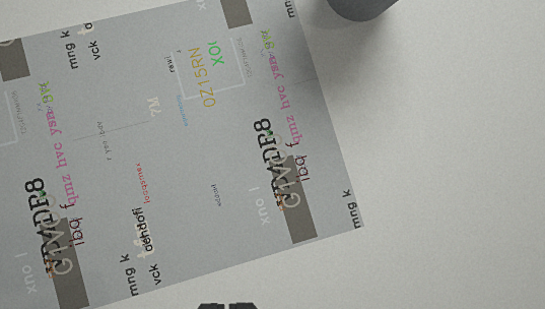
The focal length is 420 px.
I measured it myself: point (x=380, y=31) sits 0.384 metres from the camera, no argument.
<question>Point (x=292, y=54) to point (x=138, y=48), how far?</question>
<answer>Roughly 0.127 metres</answer>
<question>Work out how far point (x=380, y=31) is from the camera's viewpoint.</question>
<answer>0.384 metres</answer>
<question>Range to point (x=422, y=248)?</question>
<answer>Roughly 0.356 metres</answer>
